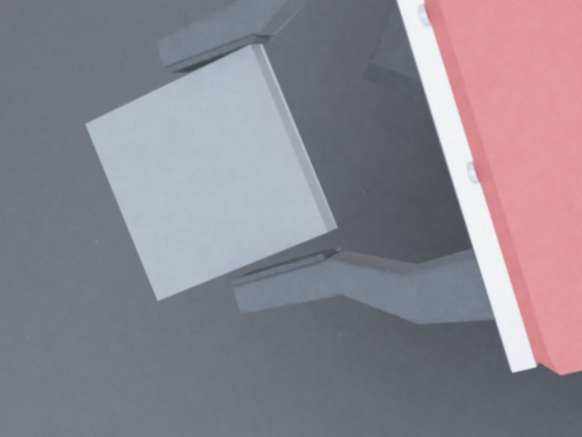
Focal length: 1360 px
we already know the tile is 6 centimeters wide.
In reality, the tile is 6 centimeters wide.
